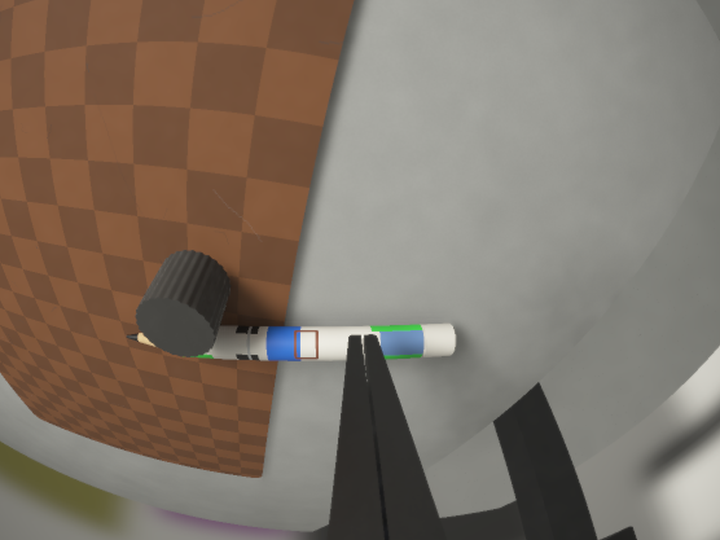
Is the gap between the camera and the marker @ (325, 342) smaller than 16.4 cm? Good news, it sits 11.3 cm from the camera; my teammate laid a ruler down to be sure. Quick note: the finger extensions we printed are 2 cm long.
Yep.
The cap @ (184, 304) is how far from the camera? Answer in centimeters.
8.1
